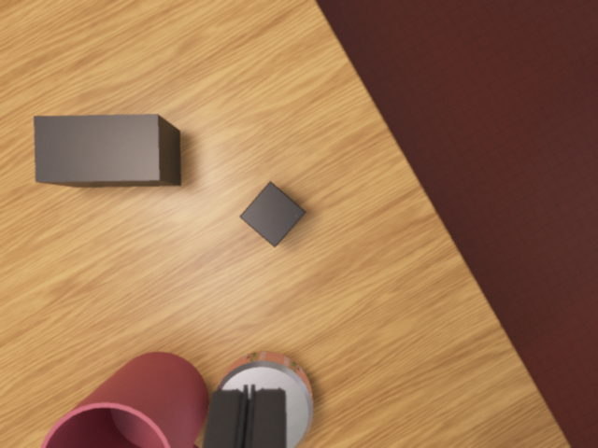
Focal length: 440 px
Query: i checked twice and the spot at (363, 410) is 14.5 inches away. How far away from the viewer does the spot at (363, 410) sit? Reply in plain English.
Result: The z-distance from the camera to the spot at (363, 410) is 14.5 inches.
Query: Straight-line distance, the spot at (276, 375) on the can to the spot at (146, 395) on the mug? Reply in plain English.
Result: The 3D distance between the spot at (276, 375) on the can and the spot at (146, 395) on the mug comes to 3.8 inches.
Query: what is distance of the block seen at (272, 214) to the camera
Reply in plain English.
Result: The block seen at (272, 214) sits 13 inches from the camera.
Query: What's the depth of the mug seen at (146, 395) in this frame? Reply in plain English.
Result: The distance between the lens and the mug seen at (146, 395) is 11.3 inches.
